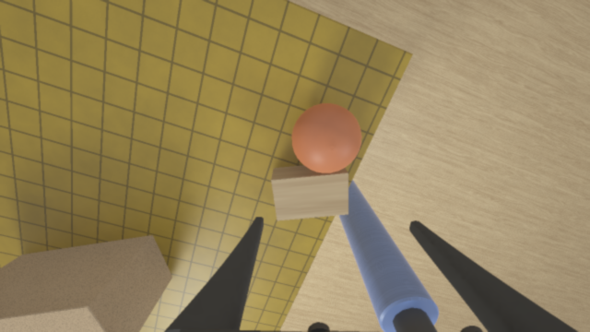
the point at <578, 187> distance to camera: 1.323 metres
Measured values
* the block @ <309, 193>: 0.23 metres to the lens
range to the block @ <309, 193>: 0.23 metres
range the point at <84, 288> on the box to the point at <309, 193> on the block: 0.243 metres
